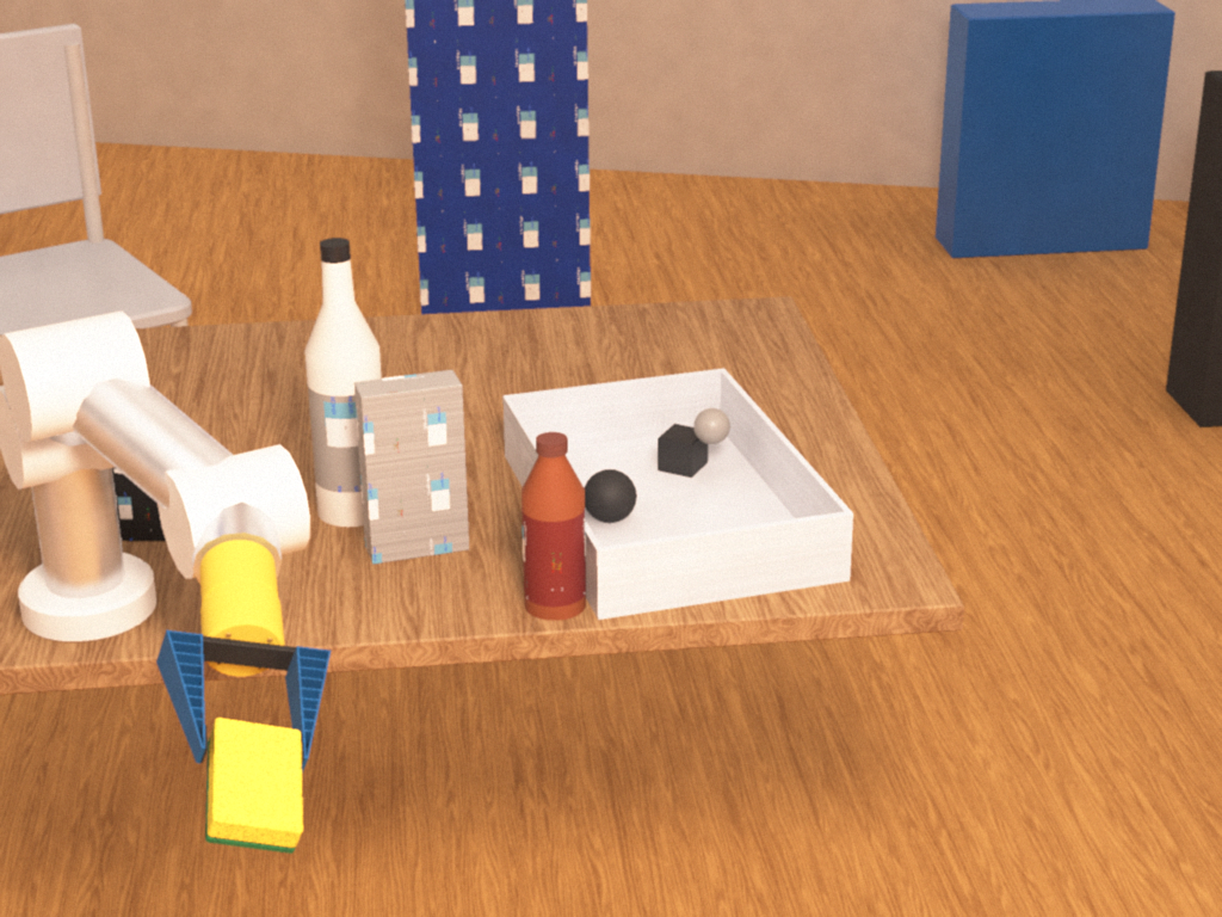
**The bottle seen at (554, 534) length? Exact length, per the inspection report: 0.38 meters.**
0.38 meters

